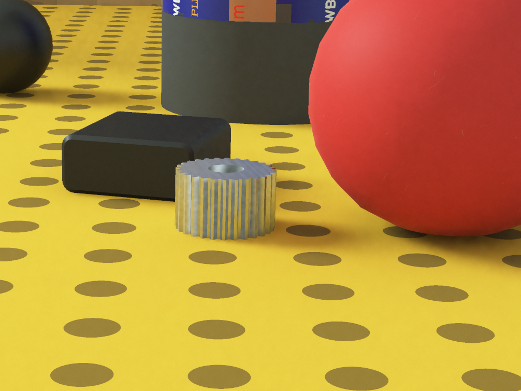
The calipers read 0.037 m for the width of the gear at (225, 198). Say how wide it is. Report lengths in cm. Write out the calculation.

Physical span = 3.7 cm (as stated)
So the width is 3.7 cm.
